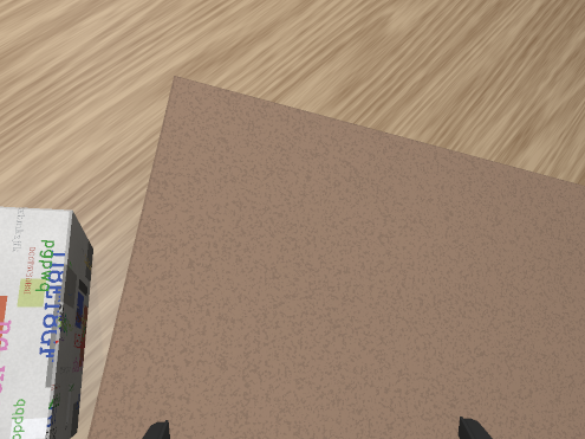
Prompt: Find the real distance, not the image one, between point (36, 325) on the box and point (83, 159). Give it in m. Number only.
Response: 0.101

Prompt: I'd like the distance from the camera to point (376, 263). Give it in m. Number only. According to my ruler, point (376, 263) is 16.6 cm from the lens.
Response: 0.166

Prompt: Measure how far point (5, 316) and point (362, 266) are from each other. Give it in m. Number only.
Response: 0.116

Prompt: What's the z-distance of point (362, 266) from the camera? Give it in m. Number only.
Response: 0.164

